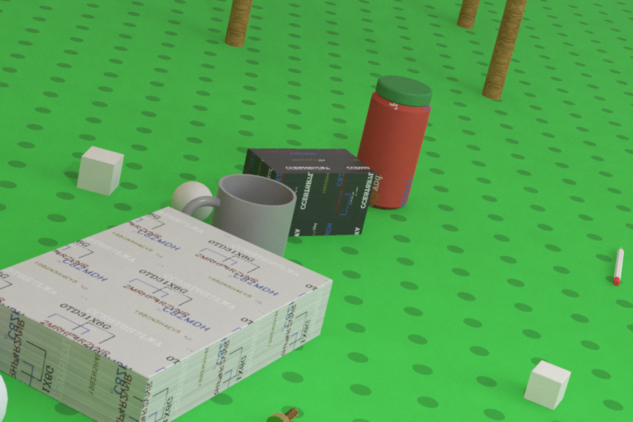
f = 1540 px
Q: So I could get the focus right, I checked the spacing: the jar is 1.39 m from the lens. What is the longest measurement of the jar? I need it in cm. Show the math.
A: Depth = 139.0 cm (from the question)
Edge pixels: (374, 208), (407, 78)
Size in pixels = sqrt((407 - 374)^2 + (208 - 78)^2) = 134 px
Actual size = depth * size in pixels / focal length = 139.0 * 134 / 1540 = 12.1 cm
